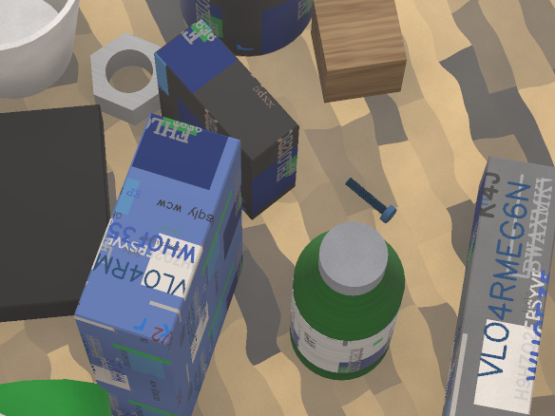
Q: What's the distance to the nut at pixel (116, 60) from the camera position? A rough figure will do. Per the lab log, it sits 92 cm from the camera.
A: 92 cm
